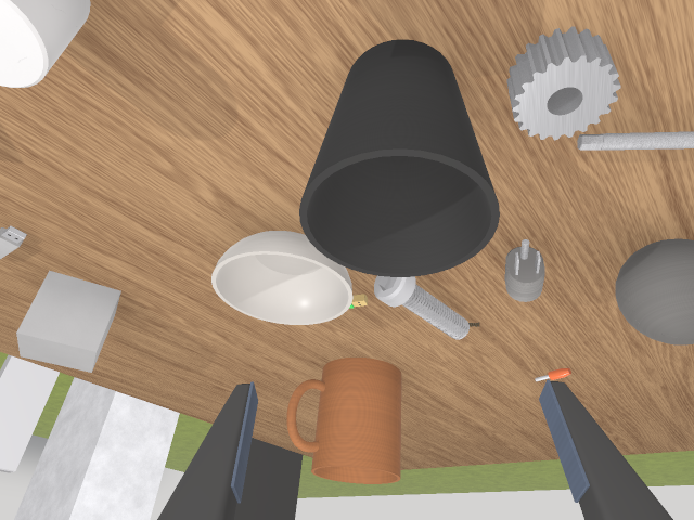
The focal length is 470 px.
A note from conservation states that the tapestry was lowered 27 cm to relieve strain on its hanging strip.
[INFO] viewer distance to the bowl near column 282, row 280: 37.1 cm.
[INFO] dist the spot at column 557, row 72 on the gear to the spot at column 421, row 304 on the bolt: 20.1 cm.
